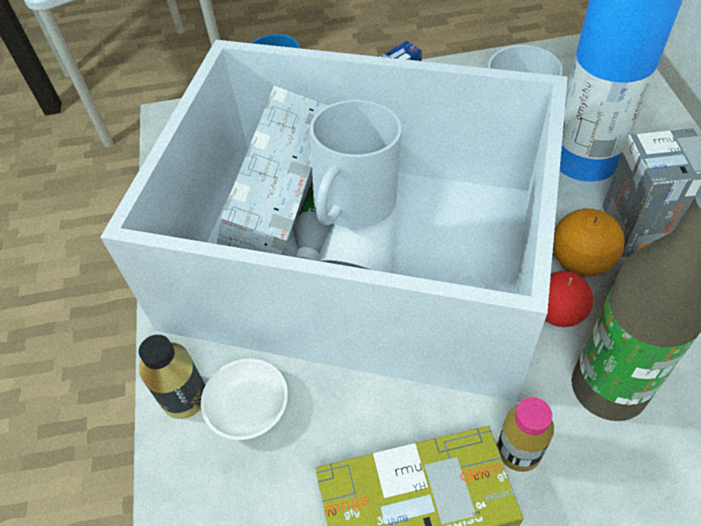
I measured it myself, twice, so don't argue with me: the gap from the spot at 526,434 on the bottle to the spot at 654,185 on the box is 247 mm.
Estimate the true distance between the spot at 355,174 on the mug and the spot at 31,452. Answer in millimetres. 928
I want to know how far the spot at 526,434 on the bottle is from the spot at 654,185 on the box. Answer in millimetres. 247
